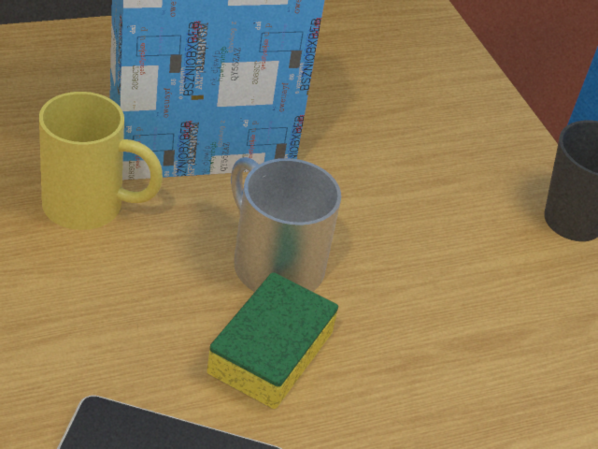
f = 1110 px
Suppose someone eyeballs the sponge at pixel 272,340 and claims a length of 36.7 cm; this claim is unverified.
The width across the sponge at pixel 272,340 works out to 6.7 cm.
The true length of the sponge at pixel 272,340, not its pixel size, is 10 cm.
